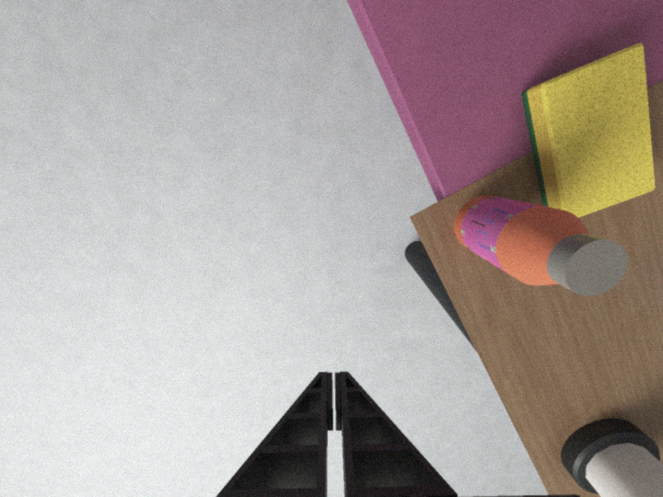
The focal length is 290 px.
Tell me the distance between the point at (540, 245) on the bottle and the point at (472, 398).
134.3 cm

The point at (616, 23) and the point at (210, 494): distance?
199 cm

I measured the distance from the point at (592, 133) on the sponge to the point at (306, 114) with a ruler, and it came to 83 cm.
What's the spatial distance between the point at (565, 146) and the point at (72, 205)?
134 cm

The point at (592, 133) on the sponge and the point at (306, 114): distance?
83 cm

